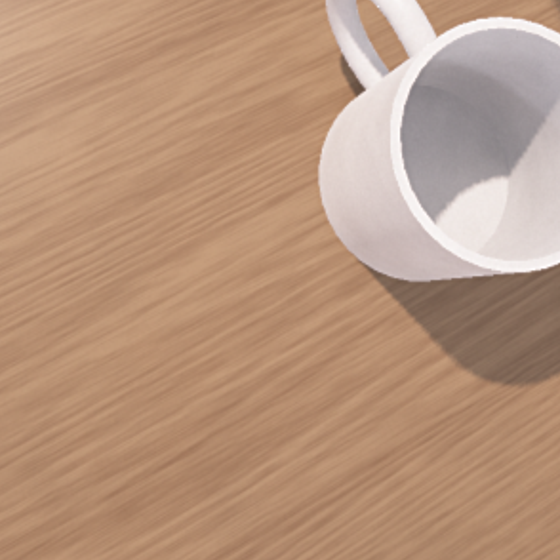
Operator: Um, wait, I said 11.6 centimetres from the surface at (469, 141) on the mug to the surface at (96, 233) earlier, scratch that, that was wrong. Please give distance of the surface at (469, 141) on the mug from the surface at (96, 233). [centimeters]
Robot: Around 13.4 centimetres.
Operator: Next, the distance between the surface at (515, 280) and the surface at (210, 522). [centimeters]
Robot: My estimate is 13.5 centimetres.
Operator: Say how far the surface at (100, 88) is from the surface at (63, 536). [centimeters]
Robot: They're about 14.3 centimetres apart.
